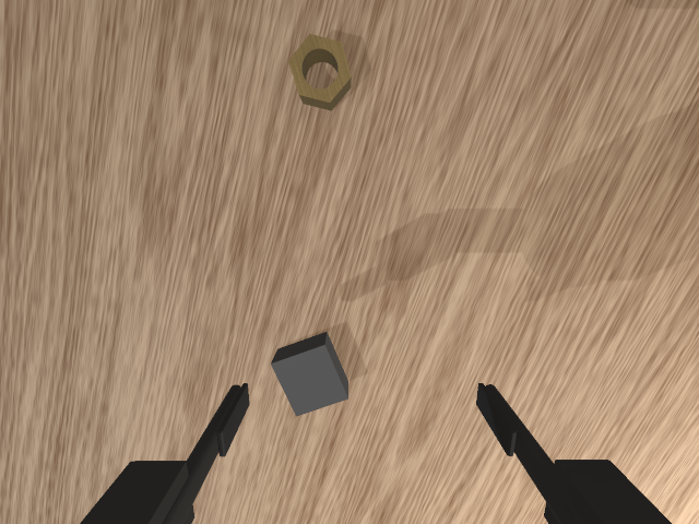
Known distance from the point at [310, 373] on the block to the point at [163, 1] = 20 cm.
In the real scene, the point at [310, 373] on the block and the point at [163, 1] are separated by 20 cm, point to point.
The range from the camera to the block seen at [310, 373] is 16.4 cm.
